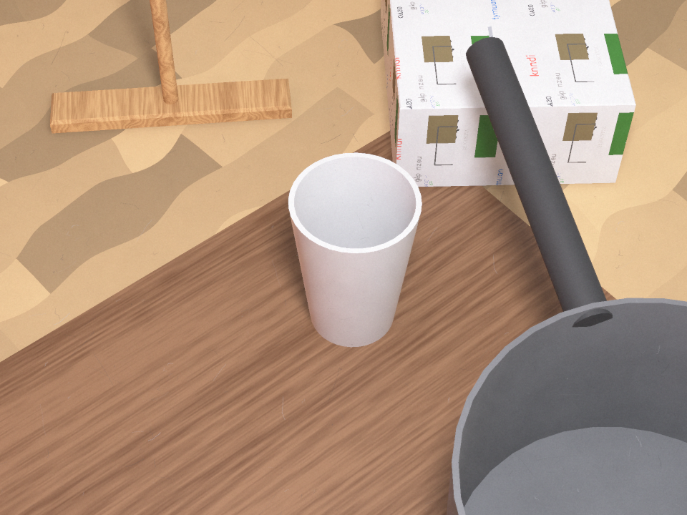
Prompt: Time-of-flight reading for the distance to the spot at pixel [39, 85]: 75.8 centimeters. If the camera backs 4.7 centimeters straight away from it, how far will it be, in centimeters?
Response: 80.5

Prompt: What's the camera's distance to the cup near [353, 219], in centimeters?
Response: 63.3

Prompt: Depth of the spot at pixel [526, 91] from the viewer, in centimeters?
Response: 66.9

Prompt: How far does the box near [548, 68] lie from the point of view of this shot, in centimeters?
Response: 68

